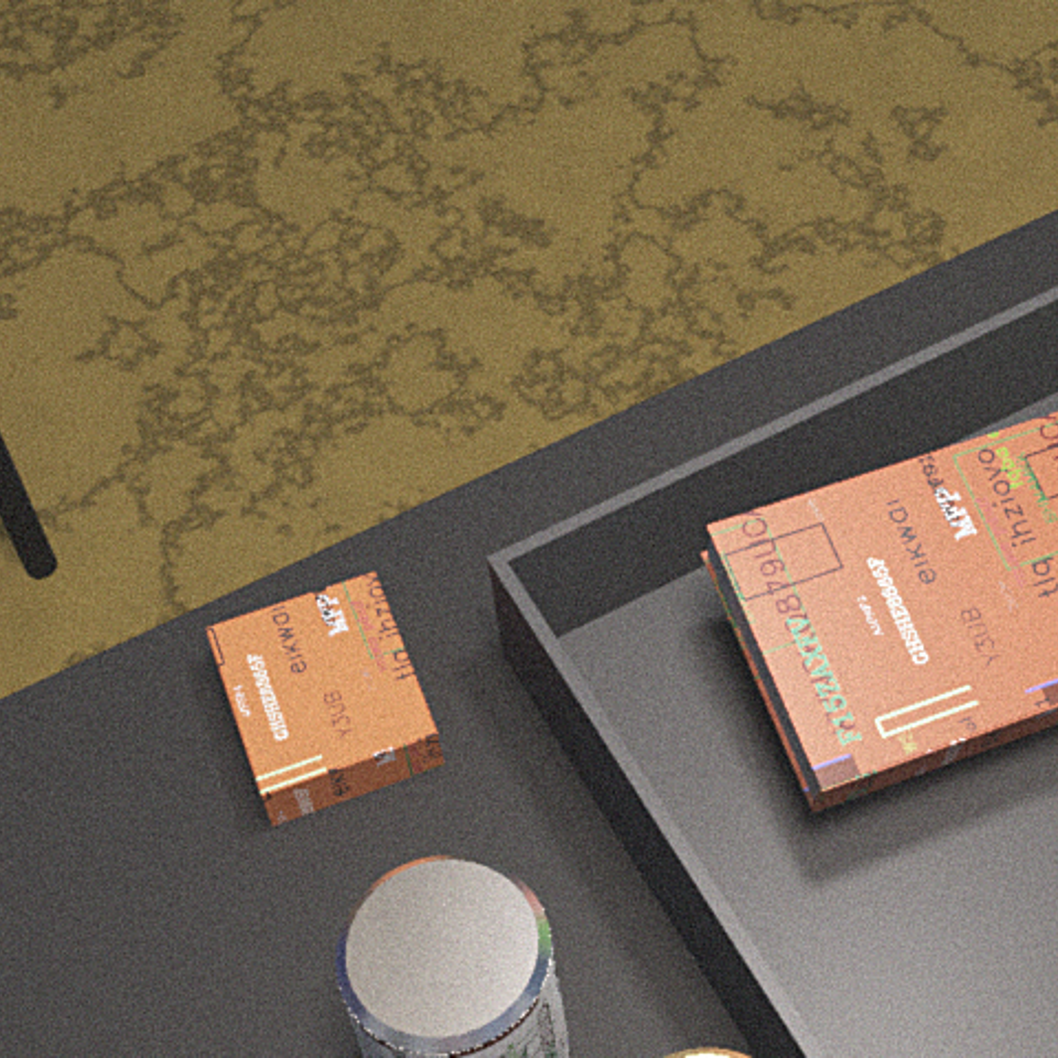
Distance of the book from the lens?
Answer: Approx. 932 mm
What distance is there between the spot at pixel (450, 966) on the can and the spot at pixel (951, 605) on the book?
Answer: Approx. 256 mm
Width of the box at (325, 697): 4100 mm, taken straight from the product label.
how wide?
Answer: About 72 mm, going by the photo. Is 4100 mm a typo?
